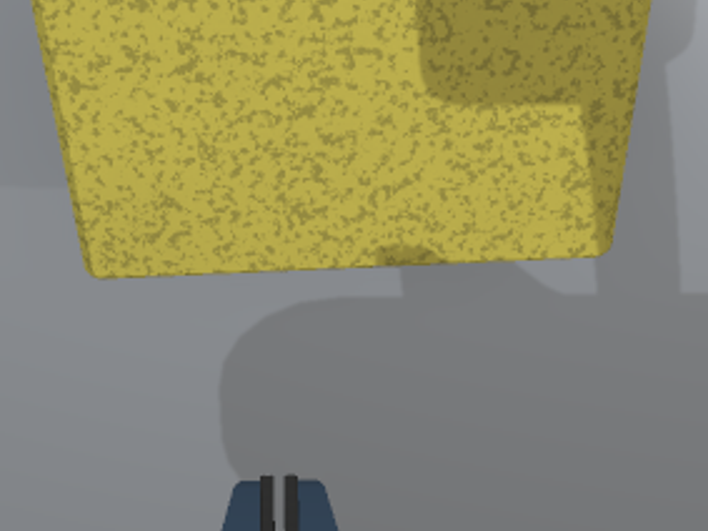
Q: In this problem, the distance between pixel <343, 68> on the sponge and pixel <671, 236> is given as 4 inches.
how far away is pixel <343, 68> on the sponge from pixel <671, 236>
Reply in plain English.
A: Pixel <343, 68> on the sponge and pixel <671, 236> are 4 inches apart.
